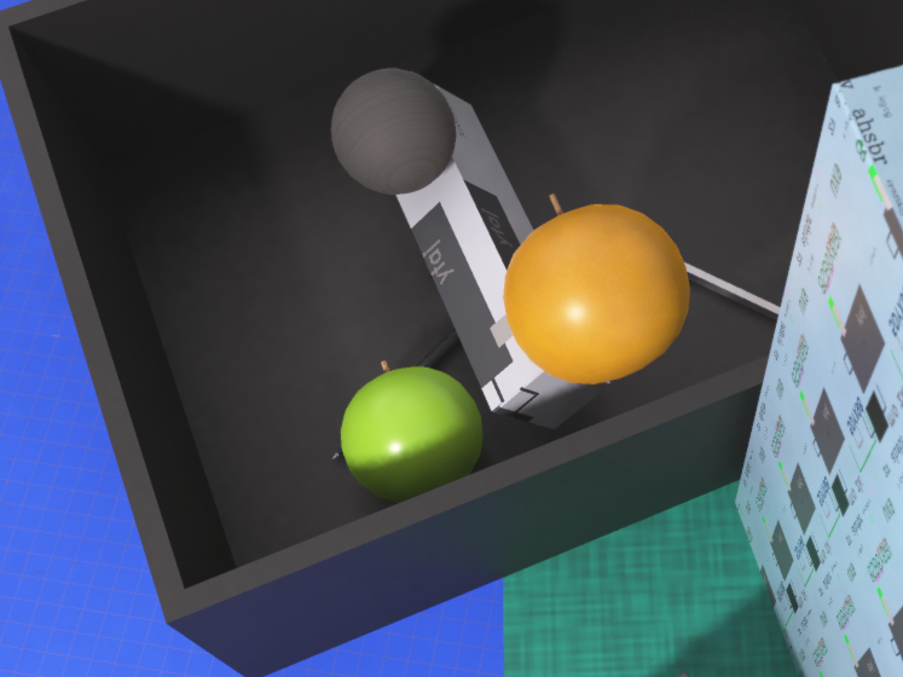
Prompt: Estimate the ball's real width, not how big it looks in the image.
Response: 5 cm.

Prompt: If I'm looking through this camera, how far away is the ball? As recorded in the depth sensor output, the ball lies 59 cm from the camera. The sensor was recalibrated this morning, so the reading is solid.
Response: 59 cm.

